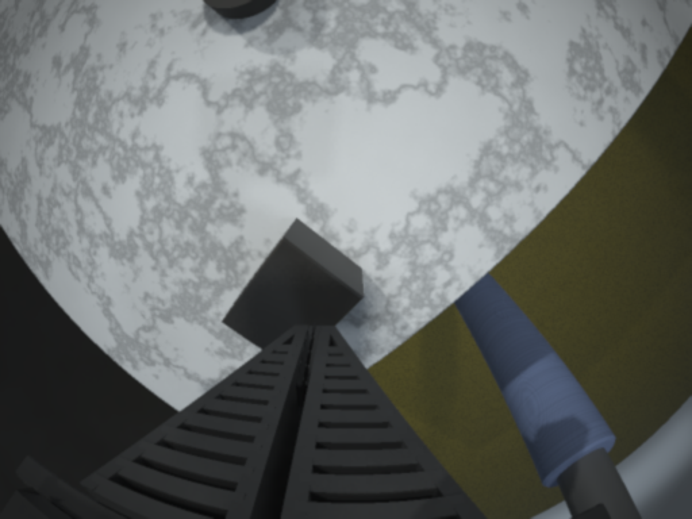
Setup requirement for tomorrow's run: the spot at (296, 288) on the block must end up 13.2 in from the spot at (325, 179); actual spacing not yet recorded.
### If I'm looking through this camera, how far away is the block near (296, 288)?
3.7 in

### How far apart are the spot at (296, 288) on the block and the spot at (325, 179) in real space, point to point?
1.6 in

